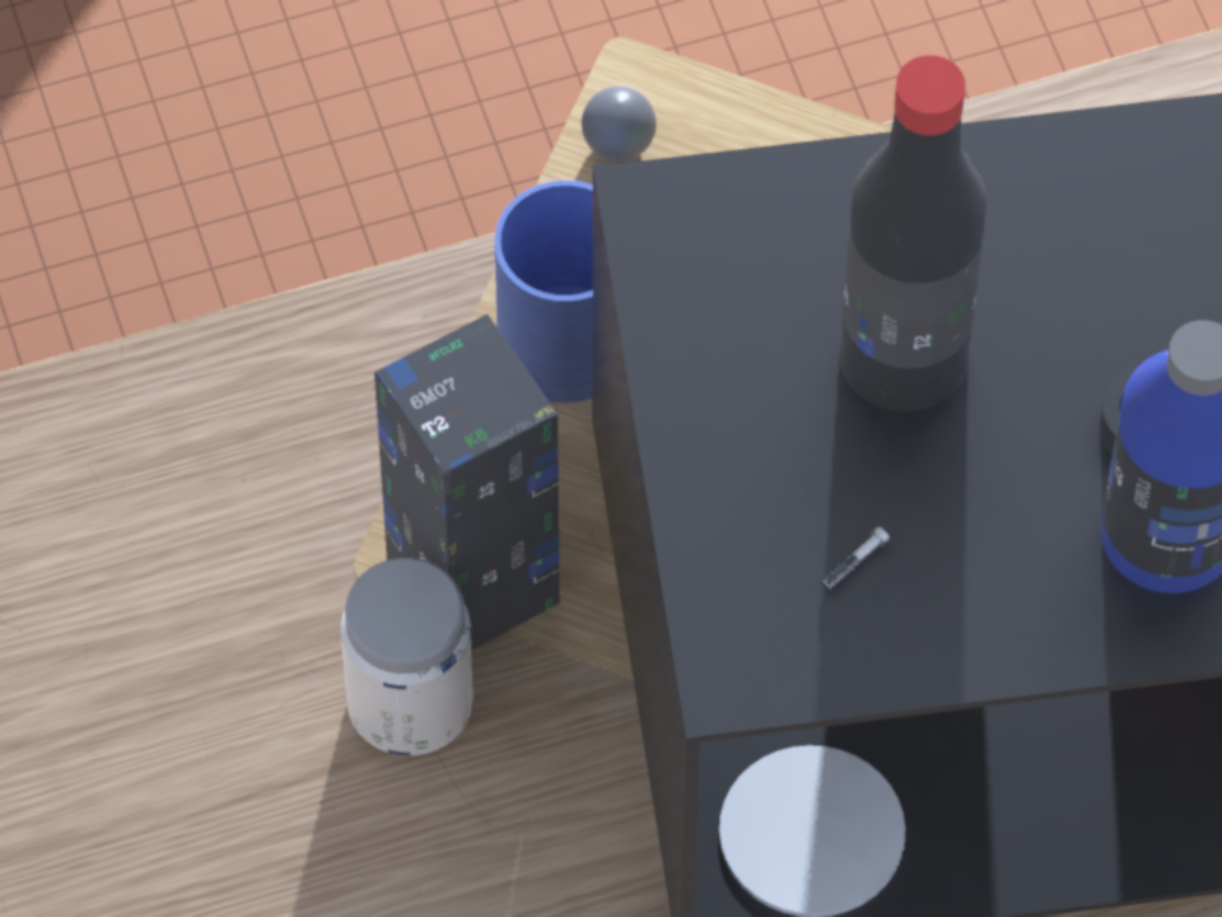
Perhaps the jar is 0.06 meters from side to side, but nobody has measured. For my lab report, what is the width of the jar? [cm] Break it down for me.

Distance from the camera ≈ 268.3 cm
Edge pixels: (343, 659), (470, 654)
Apparent size = sqrt((470 - 343)^2 + (659 - 654)^2) = 127 px
Focal length ≈ 5530 px
Physical size = distance from the camera * apparent size / focal length = 268.3 * 127 / 5530 = 6.2 cm
